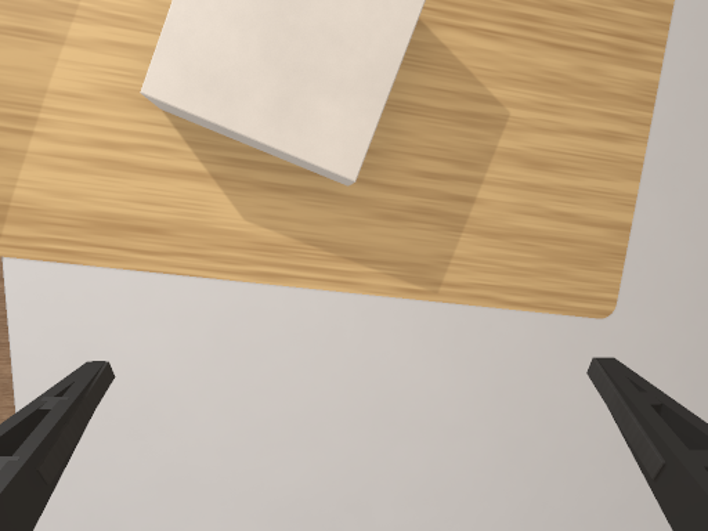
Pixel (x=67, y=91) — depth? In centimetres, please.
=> 30.8 cm
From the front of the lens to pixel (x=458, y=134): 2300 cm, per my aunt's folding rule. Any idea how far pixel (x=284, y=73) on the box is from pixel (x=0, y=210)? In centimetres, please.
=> 22.6 cm
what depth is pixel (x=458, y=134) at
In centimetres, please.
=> About 34.9 cm, going by the photo. Is 2300 cm a typo?
